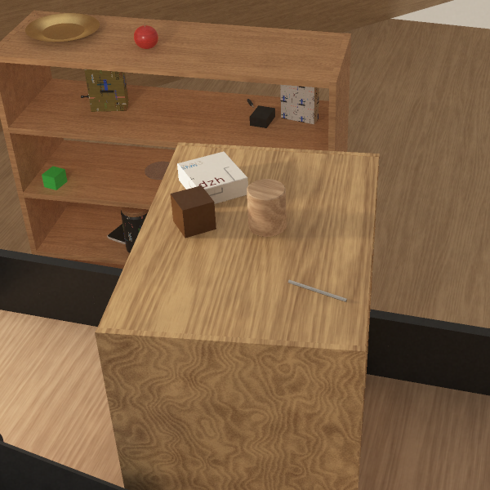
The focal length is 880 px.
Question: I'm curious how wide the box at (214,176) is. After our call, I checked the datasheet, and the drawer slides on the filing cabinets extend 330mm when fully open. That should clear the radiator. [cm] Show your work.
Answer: Depth ≈ 116.7 cm
Edge pixels: (184, 186), (242, 171)
Span in the image = √((242 − 184)² + (186 − 171)²) = 60 px
True span = depth × span in the image / focal length = 116.7 × 60 / 880 = 8.0 cm
